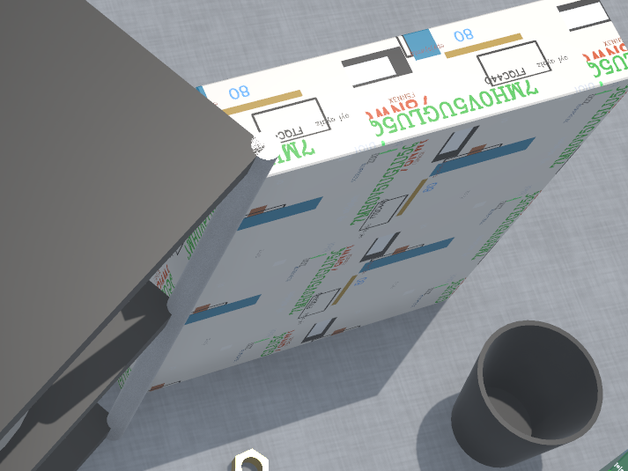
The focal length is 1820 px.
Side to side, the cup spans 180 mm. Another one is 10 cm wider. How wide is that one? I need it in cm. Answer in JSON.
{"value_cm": 28}
